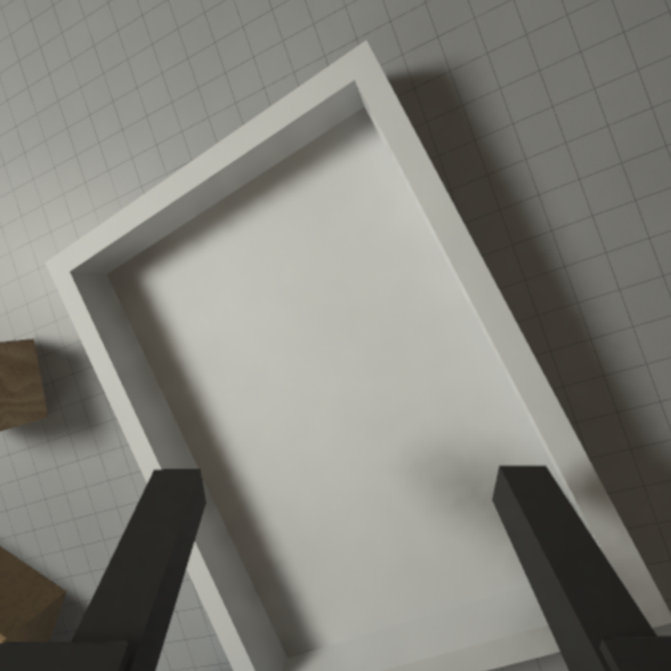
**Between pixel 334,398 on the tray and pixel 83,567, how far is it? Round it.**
5 inches

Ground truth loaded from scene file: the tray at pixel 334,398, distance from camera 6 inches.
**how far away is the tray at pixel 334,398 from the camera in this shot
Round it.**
6 inches

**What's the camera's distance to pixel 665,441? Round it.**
5 inches

